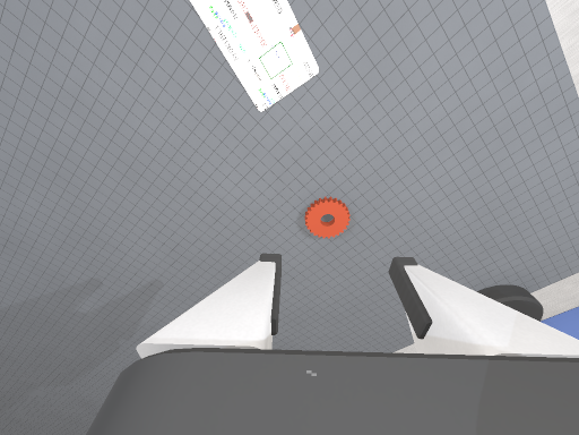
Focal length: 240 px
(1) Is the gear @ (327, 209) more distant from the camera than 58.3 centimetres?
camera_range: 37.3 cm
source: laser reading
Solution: No.
